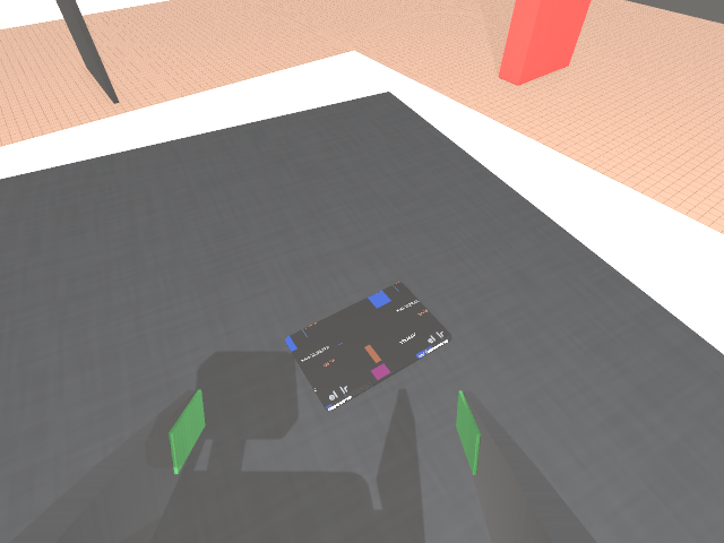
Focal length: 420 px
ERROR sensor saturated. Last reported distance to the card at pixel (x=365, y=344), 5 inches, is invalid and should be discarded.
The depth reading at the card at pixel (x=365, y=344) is 9.7 inches.
